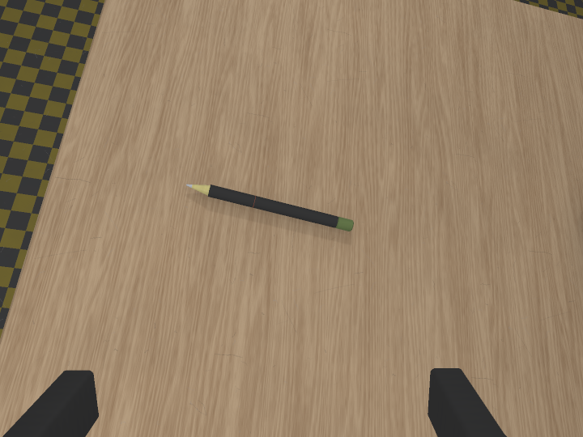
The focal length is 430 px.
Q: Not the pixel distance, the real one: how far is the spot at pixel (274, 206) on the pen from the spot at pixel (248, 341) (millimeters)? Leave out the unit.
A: 109
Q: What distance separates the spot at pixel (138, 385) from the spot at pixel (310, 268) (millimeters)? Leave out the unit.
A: 155
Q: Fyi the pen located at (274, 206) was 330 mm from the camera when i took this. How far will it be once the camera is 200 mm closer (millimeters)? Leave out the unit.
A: 130
